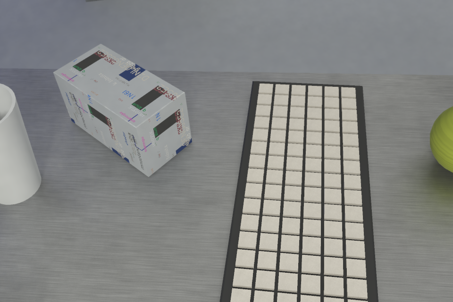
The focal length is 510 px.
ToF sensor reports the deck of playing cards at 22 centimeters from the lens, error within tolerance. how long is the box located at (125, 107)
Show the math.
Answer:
Distance from the camera ≈ 55.6 cm
Edges: (68, 63), (184, 147)
Apparent size = √((184 - 68)² + (147 - 63)²) = 143 px
True size = distance from the camera · apparent size / focal length = 55.6 · 143 / 510 = 15.6 cm
